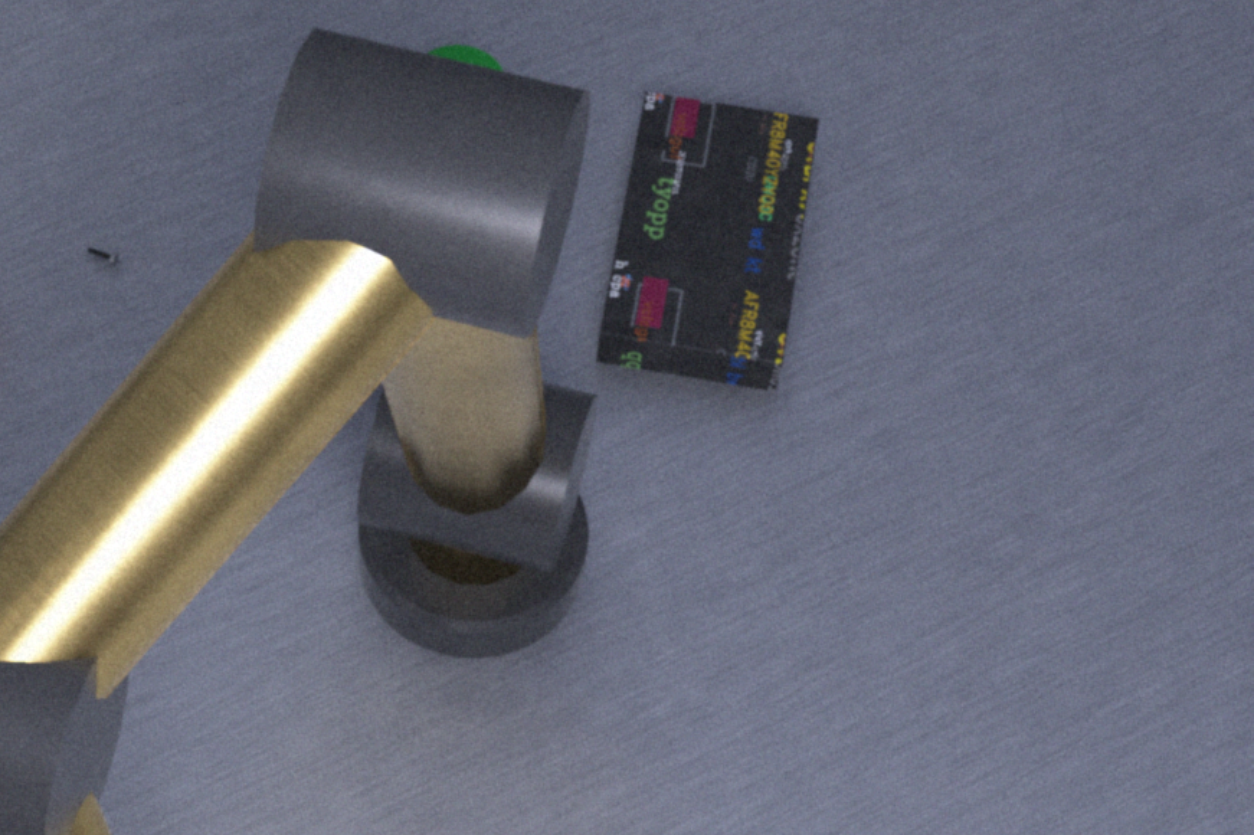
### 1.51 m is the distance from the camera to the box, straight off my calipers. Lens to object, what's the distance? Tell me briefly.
1.51 m, as you mentioned.

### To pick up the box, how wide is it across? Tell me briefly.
0.09 m

